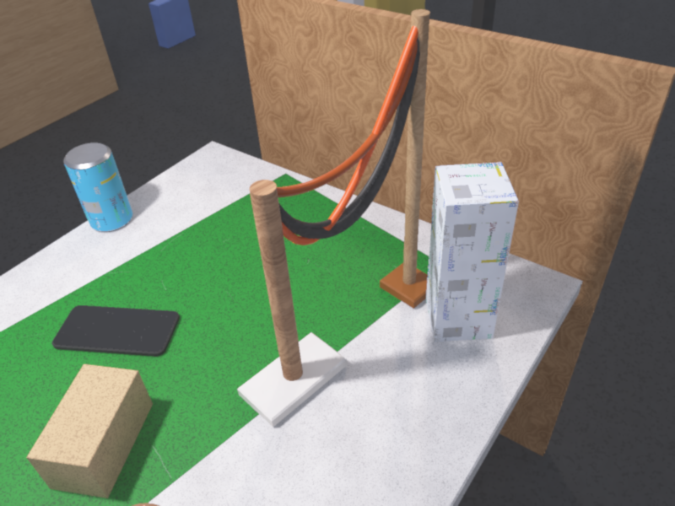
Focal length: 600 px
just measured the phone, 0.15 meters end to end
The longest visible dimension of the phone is 0.15 meters.
